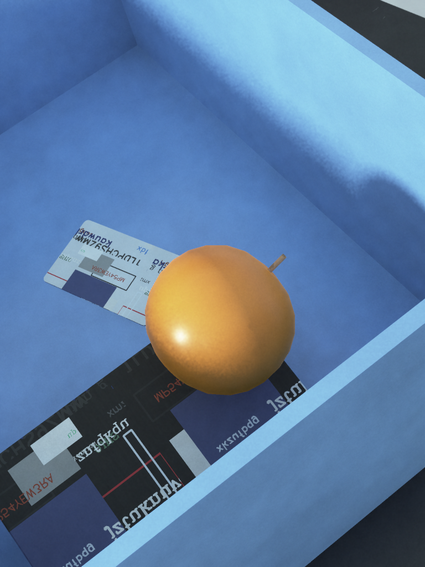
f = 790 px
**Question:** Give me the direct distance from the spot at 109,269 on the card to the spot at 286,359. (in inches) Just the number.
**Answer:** 5.4

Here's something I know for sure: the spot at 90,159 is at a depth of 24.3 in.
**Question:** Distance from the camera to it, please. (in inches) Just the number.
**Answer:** 24.3

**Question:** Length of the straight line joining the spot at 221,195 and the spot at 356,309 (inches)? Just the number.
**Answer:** 5.4

